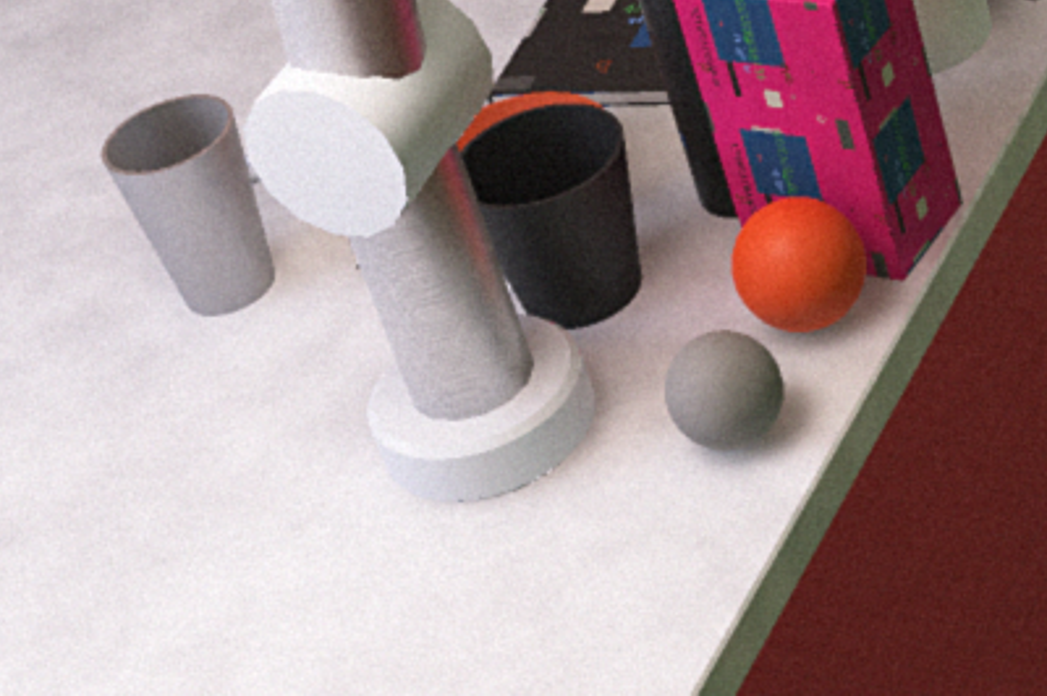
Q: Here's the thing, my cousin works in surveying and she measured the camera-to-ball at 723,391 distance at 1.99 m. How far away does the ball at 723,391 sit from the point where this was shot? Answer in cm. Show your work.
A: Depth = 199.0 cm (your figure)
So the depth is 199.0 cm.
